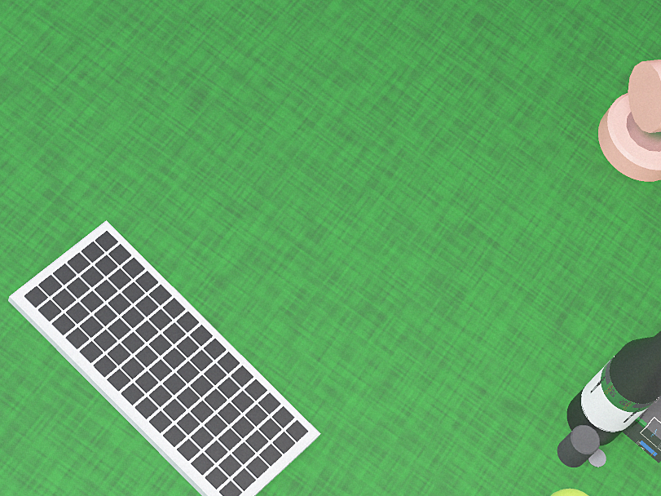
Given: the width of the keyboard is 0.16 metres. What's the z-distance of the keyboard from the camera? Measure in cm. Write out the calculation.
Actual span = 16.0 cm (from the question)
Opposite edges: (118, 411), (208, 322)
Span in the image = √((208 − 118)² + (411 − 322)²) = 127 px
Focal length ≈ 2040 px
Distance from the camera = focal length × actual span ÷ span in the image = 2040 × 16.0 ÷ 127 = 257.0 cm
